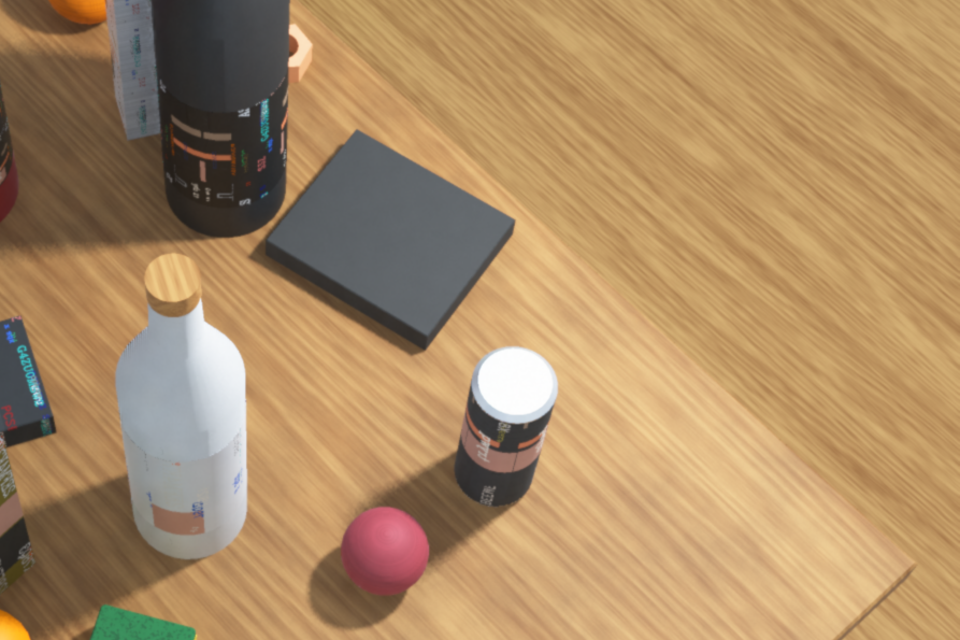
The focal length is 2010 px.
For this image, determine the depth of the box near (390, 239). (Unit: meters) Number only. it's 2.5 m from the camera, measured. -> 2.5
